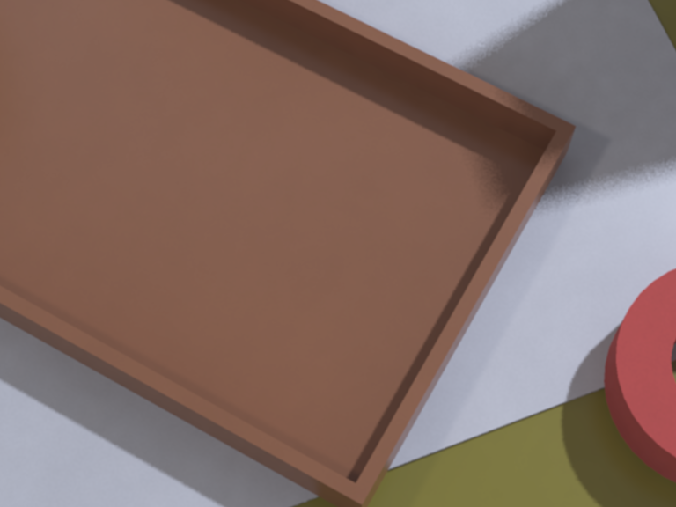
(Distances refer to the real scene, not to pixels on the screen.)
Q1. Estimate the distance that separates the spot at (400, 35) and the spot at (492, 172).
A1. roughly 0.055 metres

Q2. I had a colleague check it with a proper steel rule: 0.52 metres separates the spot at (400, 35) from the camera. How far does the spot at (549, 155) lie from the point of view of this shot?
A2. roughly 0.483 metres

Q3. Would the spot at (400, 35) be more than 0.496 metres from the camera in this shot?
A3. yes

